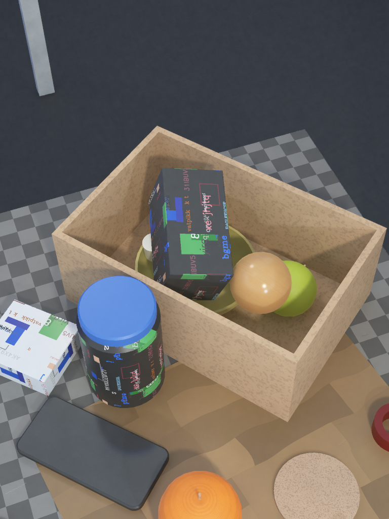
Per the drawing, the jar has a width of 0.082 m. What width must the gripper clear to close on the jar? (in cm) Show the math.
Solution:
Actual size ≈ 8.2 cm (from the question)
So the width is 8.2 cm.
